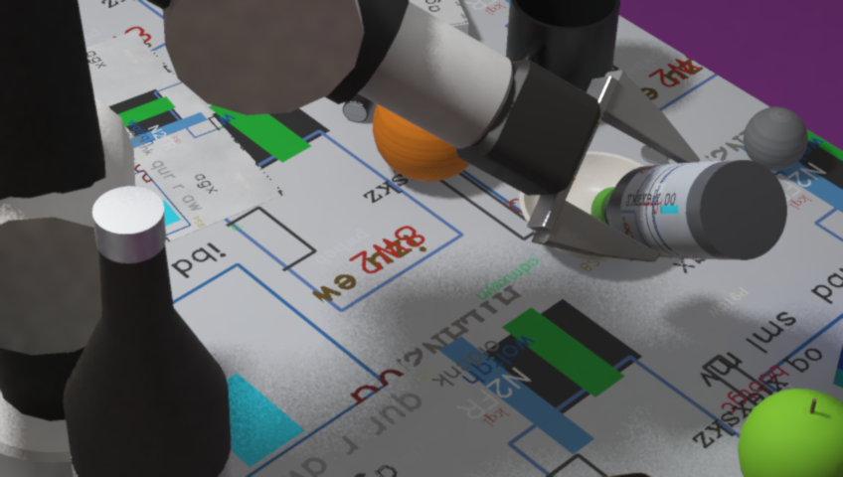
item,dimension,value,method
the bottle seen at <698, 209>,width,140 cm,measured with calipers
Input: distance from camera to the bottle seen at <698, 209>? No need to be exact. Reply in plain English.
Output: The depth is 103 cm.
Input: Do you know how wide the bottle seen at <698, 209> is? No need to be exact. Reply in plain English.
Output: I think there's been a mix-up: it looks like 5 cm, not 140 cm.
